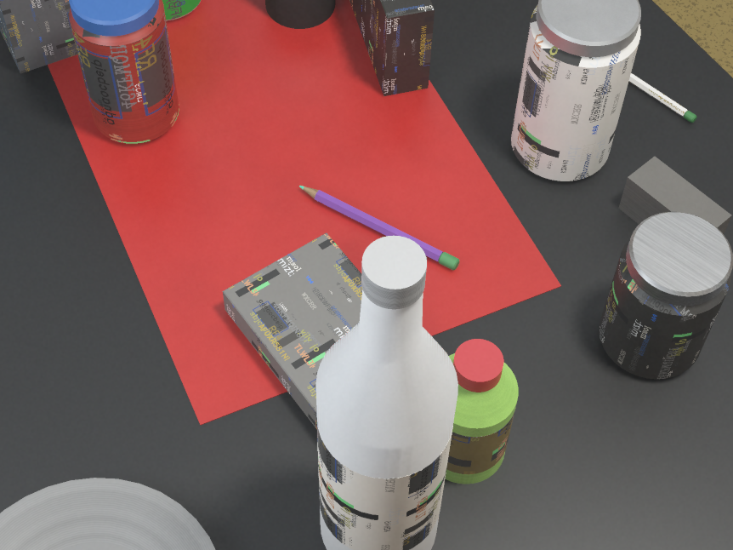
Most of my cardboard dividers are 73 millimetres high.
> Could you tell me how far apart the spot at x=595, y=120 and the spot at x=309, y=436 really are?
about 309 millimetres
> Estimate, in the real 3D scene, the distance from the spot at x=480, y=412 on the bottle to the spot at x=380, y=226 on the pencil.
about 221 millimetres
